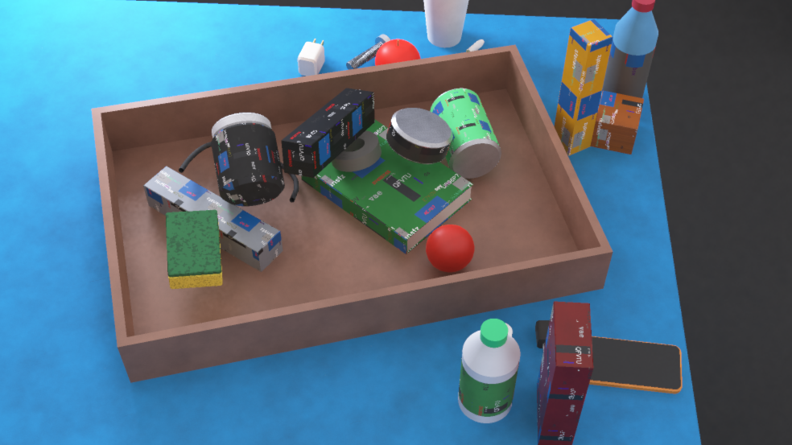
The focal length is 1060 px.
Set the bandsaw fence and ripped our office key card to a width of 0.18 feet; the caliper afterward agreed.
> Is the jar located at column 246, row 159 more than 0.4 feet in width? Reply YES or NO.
NO
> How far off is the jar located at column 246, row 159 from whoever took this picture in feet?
4.3
